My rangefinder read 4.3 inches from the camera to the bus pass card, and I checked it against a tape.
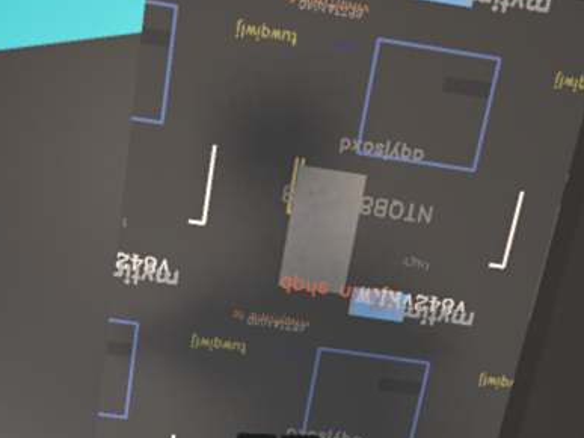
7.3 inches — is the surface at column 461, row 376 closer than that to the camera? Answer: nope
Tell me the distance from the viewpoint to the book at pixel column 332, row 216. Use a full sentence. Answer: The book at pixel column 332, row 216 is at a depth of 8.4 inches.
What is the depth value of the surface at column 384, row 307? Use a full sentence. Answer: The depth at the surface at column 384, row 307 is 8.7 inches.
